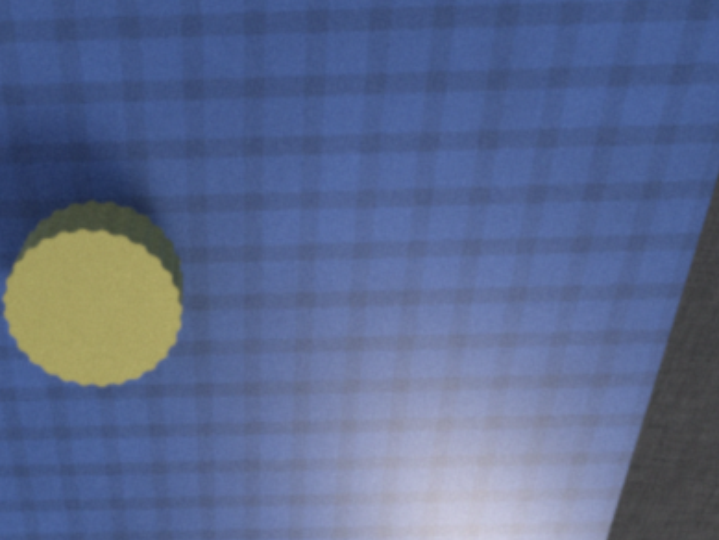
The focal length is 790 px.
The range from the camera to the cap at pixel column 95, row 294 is 21.9 centimeters.
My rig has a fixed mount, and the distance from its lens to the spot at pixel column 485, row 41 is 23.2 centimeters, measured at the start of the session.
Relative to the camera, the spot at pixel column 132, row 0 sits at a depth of 20.8 centimeters.
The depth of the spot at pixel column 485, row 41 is 23.2 centimeters.
